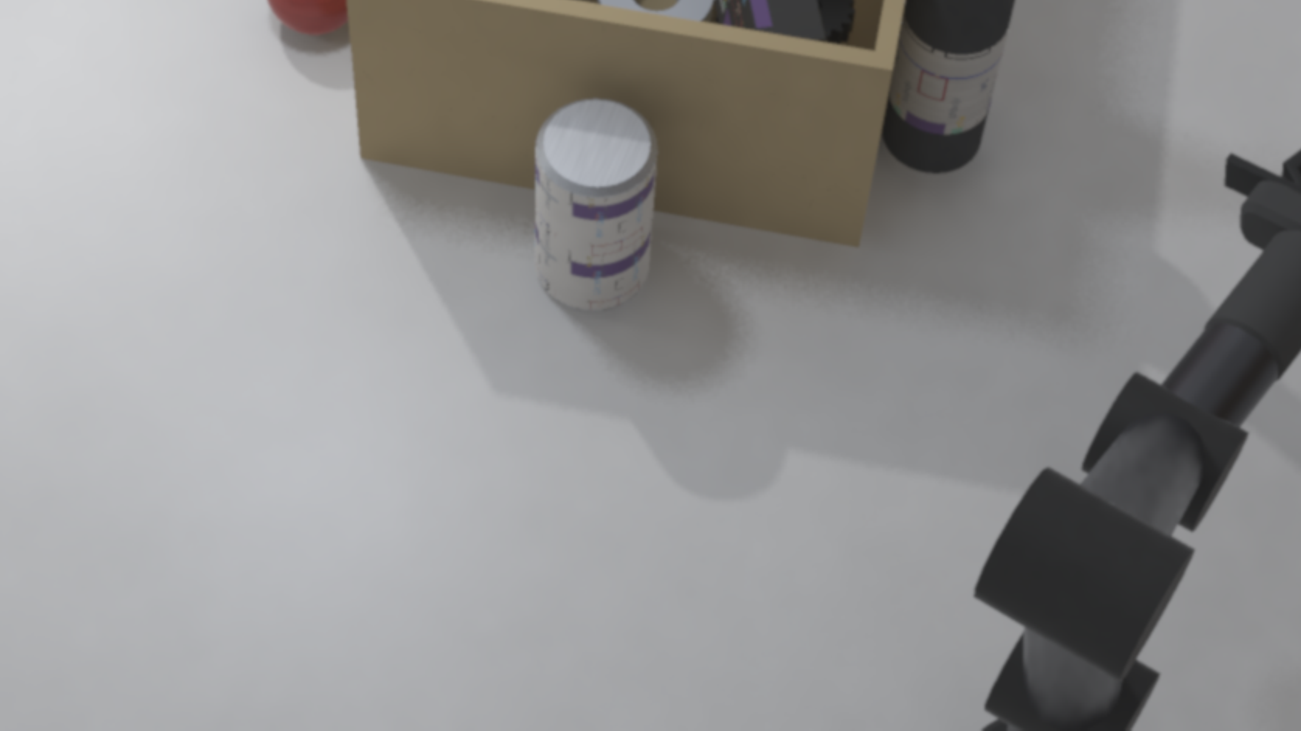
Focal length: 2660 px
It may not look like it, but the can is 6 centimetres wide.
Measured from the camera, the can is 135 centimetres away.
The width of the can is 6 centimetres.
